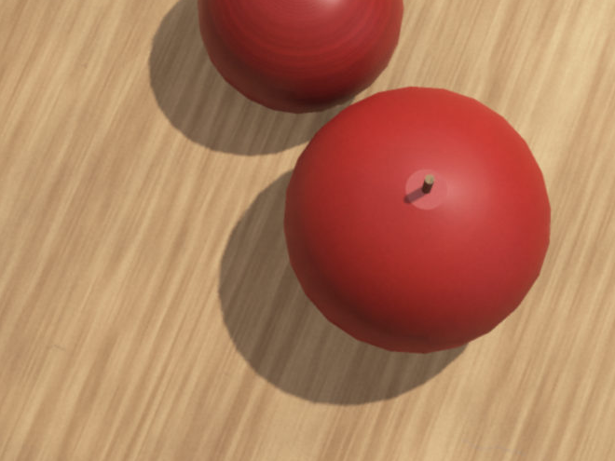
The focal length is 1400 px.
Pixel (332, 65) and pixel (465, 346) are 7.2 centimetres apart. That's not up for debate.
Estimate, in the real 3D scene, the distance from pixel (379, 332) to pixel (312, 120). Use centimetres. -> Roughly 6.7 centimetres.
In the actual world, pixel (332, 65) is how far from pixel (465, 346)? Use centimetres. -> 7.2 centimetres.
